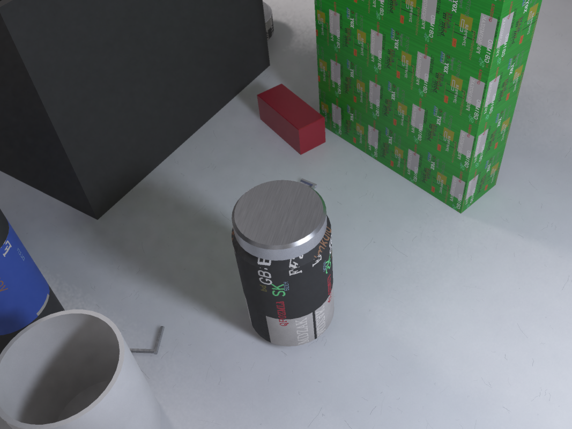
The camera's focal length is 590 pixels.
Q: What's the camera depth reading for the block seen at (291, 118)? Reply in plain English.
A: About 23.8 in from the camera.
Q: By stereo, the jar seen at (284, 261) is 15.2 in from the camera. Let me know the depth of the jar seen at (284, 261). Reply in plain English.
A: 15.2 in.
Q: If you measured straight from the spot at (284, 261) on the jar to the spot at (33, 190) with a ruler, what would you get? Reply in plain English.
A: Straight line: 13.8 in.
